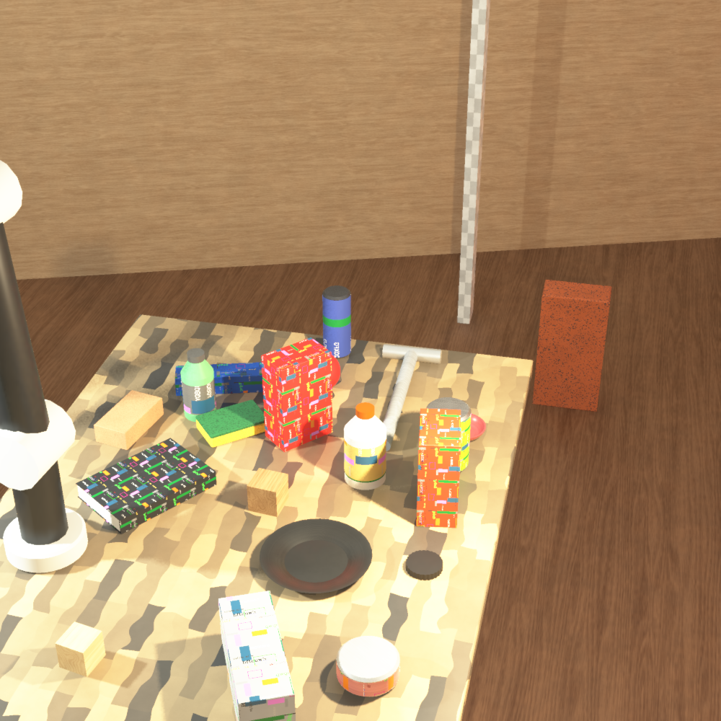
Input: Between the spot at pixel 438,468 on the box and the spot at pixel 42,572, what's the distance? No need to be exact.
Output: approximately 0.6 metres
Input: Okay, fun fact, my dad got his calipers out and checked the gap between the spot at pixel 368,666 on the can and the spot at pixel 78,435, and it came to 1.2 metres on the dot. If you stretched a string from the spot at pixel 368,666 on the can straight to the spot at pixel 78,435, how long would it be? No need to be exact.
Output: 1.2 metres
